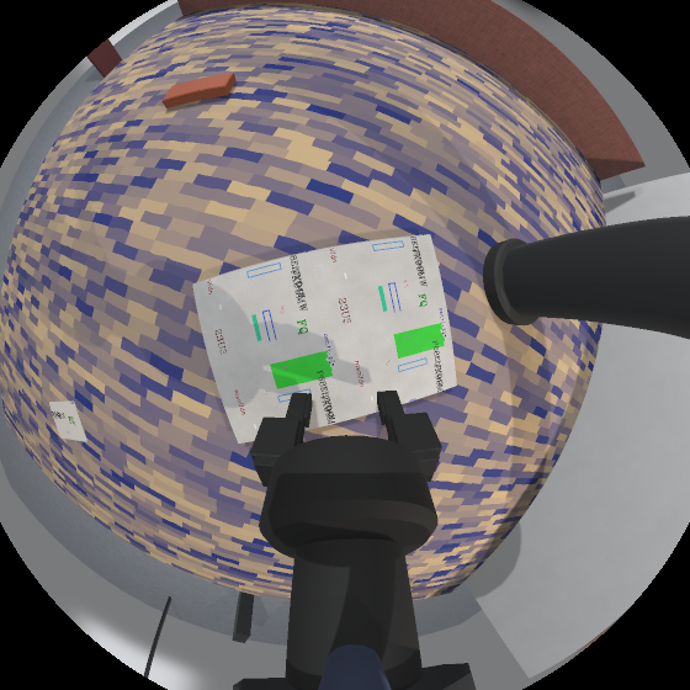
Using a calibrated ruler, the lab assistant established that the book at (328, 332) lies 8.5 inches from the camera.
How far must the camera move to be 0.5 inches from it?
That would be 8 inches.
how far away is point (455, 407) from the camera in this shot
10.3 inches from the camera.
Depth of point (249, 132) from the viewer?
7.4 inches.
